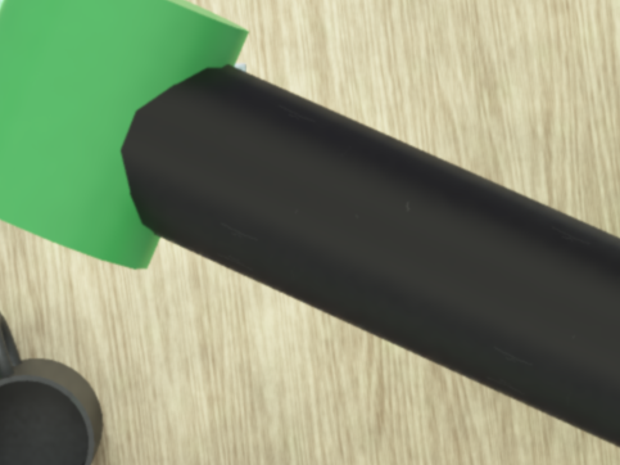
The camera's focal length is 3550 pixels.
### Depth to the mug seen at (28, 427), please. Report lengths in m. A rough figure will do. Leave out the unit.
2

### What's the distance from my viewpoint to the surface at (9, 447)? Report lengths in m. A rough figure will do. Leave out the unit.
2

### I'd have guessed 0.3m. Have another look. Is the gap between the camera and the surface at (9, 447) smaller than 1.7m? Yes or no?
no

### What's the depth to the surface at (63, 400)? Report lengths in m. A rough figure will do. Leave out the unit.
2

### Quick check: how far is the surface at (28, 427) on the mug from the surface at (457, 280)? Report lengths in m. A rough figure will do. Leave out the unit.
0.7

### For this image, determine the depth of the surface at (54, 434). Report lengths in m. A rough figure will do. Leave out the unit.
2

